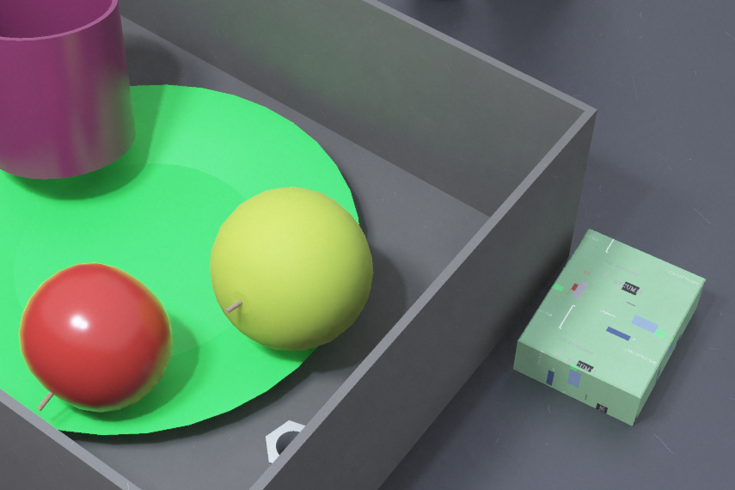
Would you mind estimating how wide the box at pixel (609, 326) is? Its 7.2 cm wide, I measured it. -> According to the information above, 7.2 cm.
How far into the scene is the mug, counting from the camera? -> Depth: 72 cm.
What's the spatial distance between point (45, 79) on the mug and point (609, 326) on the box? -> Straight line: 32.6 cm.
